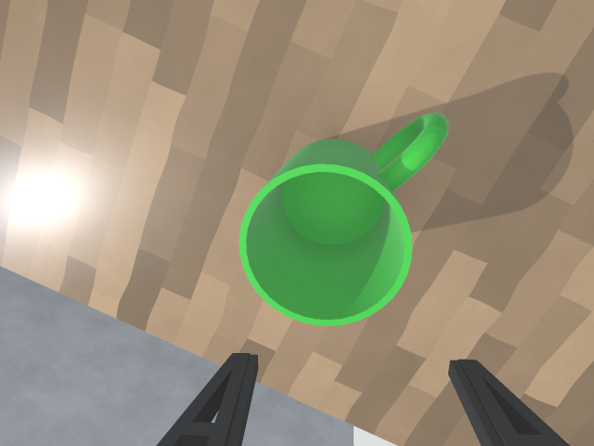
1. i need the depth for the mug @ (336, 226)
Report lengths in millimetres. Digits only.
250
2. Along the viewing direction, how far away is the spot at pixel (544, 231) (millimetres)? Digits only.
238
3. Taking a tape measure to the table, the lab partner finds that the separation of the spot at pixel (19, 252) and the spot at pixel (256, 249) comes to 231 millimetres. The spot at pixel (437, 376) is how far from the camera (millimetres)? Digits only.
294
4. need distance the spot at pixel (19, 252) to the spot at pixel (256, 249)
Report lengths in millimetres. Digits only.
231
